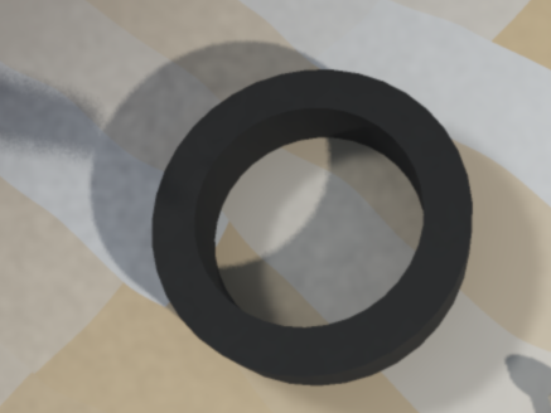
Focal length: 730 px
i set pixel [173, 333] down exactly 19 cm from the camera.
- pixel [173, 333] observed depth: 19 cm
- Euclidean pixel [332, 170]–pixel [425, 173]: 3 cm
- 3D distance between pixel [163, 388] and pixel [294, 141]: 7 cm
